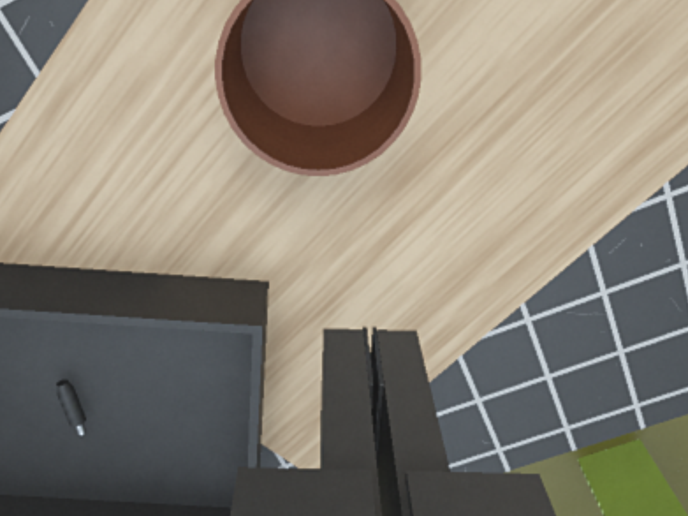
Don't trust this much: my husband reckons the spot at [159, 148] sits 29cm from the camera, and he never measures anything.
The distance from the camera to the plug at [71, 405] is 44.8cm.
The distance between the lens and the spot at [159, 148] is 38.4cm.
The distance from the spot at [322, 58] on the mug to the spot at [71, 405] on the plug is 29.1cm.
